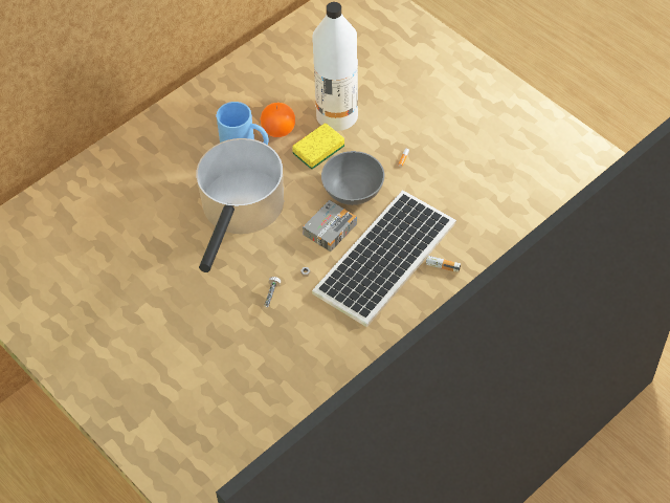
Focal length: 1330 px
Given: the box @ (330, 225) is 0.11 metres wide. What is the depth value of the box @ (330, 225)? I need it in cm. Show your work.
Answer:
True size = 11.0 cm, as given
Endpoints: (315, 241), (344, 210)
Size in the image = √((344 − 315)² + (241 − 210)²) = 42 px
Distance = focal length × true size / size in the image = 1330 × 11.0 / 42 = 348.3 cm
